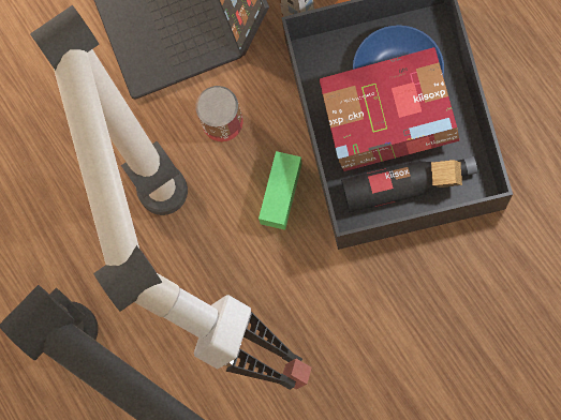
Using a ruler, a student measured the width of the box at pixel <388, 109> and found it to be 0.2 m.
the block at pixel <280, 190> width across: 0.05 m.
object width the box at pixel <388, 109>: 0.2 m.
